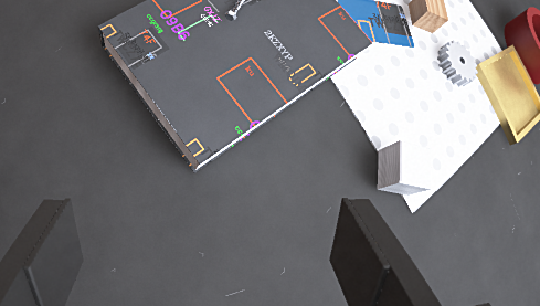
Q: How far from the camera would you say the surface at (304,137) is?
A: 12.1 inches
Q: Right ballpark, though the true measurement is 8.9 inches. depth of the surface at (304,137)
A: 8.9 inches
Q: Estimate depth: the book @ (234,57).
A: 7.8 inches
